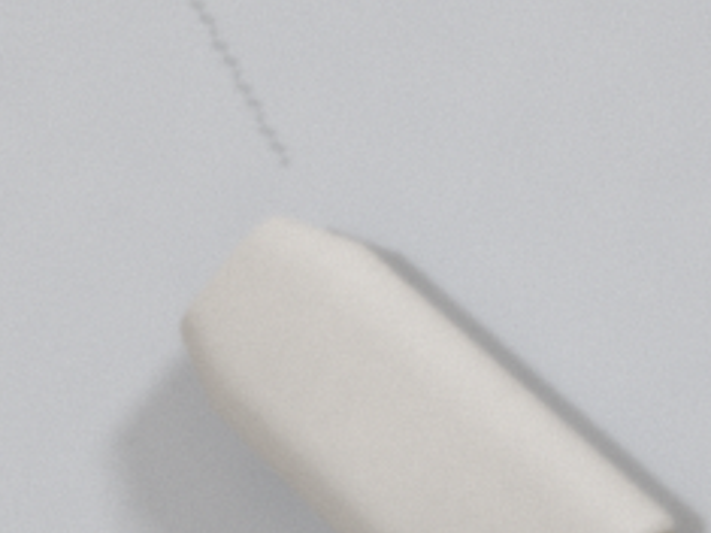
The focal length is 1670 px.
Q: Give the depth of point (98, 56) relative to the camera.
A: Its depth is about 13.9 centimeters.
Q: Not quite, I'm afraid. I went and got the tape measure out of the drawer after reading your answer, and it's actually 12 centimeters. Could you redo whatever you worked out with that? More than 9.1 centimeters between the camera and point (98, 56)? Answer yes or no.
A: Yes
